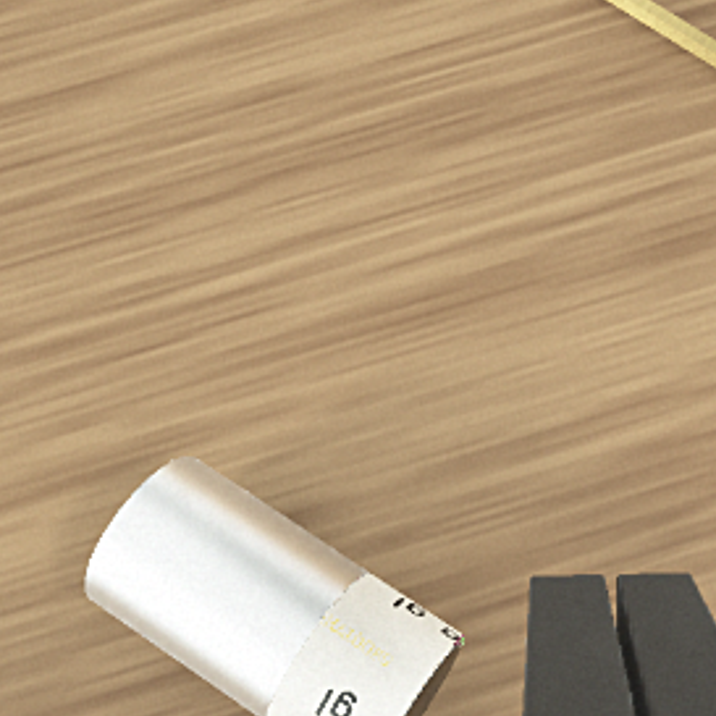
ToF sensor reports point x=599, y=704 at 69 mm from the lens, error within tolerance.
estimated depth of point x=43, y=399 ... 172 mm.
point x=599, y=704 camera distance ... 69 mm.
